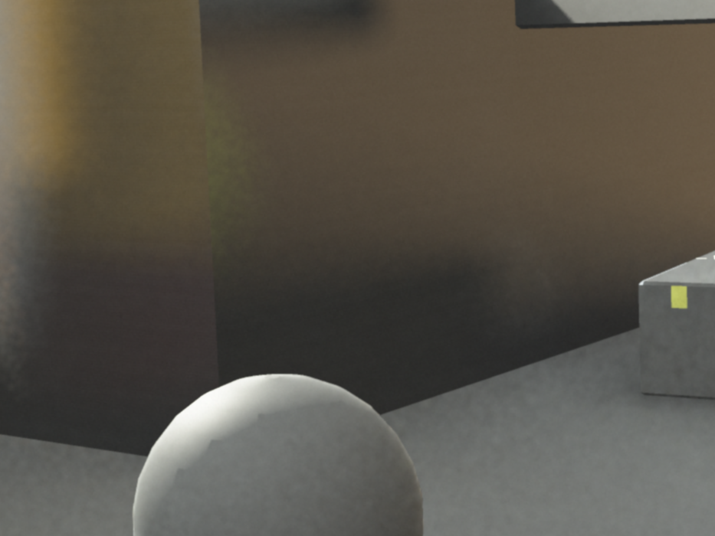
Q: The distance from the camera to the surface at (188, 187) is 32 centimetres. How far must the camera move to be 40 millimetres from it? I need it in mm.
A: 280 millimetres
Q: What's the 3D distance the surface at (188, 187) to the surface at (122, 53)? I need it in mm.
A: About 28 millimetres
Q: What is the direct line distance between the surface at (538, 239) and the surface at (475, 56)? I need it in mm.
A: About 49 millimetres
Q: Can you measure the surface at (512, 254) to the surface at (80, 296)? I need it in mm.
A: About 107 millimetres
